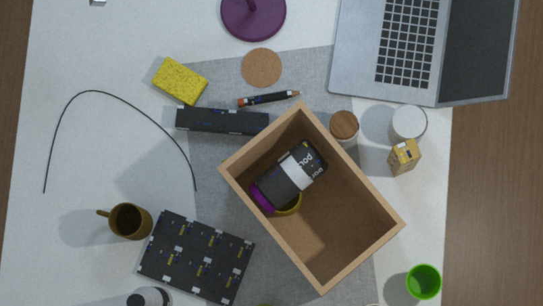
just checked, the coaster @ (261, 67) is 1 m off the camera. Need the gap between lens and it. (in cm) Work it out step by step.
Depth: about 100.0 cm, as given
Answer: 100.0 cm
